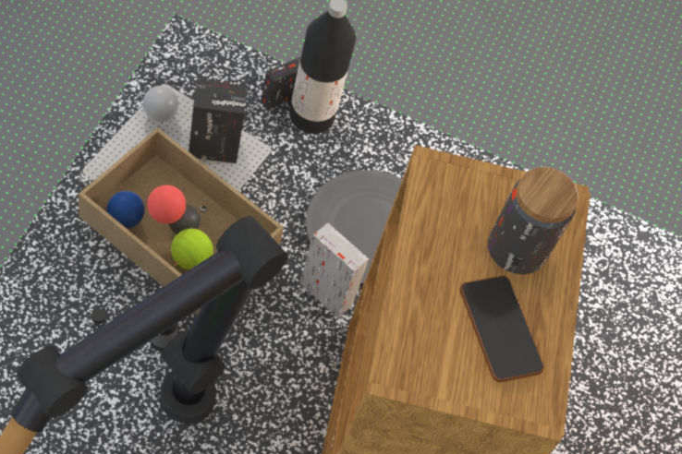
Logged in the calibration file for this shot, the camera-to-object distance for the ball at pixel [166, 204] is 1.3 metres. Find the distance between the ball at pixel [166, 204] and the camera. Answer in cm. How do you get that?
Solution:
Depth: about 130.0 cm (your figure)
Answer: 130.0 cm
